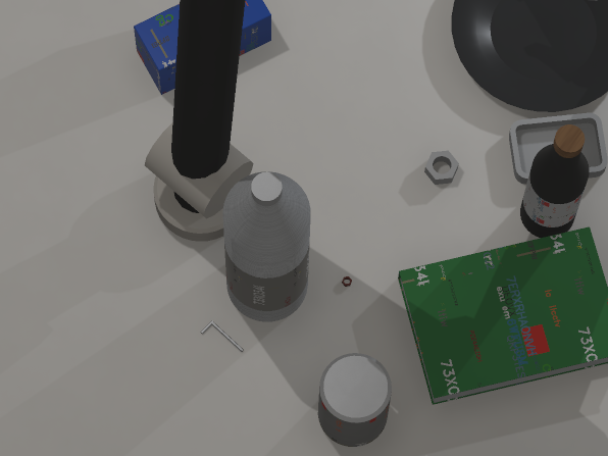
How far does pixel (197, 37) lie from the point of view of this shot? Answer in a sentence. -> Seen from the camera, pixel (197, 37) lies at a depth of 2.46 m.
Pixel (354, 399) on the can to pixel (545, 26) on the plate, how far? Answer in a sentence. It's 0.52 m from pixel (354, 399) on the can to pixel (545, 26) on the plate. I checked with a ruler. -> The 3D distance between pixel (354, 399) on the can and pixel (545, 26) on the plate comes to 0.52 m.
